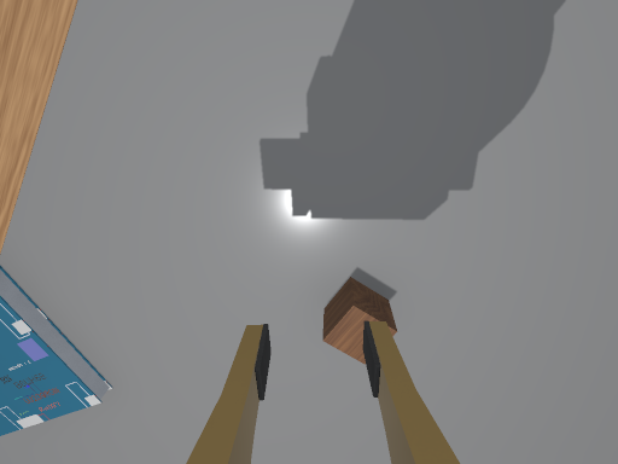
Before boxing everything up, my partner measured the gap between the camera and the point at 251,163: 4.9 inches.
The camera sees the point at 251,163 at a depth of 4.9 inches.
